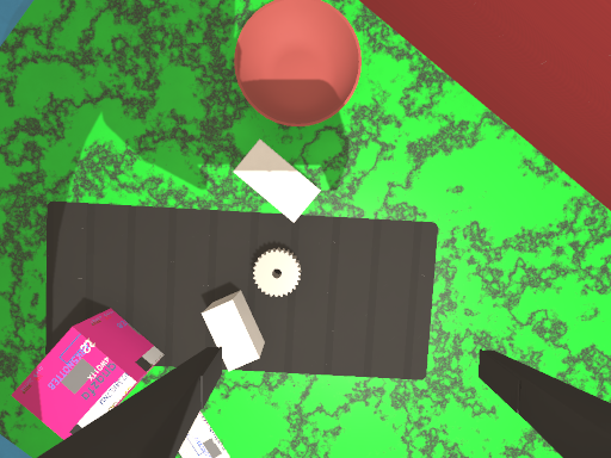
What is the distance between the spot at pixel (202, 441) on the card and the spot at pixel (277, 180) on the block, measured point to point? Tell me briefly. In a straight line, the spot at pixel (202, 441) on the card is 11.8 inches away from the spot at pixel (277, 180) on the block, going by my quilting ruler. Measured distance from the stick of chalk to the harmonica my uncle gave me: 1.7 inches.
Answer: You said it's 11.8 inches.
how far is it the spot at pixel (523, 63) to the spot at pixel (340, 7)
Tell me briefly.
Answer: 11.7 inches
